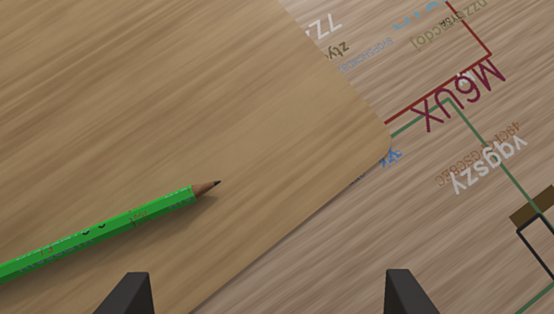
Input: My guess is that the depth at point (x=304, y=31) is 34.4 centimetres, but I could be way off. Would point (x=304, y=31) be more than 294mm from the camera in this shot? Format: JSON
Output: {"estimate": false}
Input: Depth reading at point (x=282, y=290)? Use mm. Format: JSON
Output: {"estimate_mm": 178}
